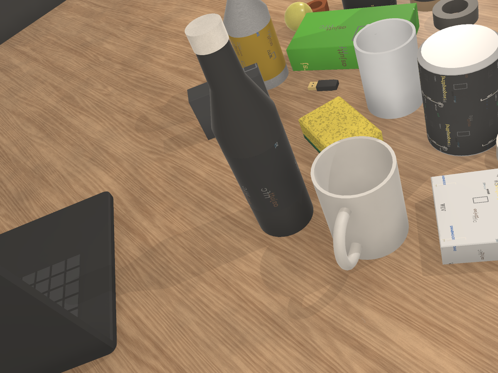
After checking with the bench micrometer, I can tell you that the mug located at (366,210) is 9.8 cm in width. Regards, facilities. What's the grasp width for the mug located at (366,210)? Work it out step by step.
Actual size = 9.8 cm, as given
So the width is 9.8 cm.
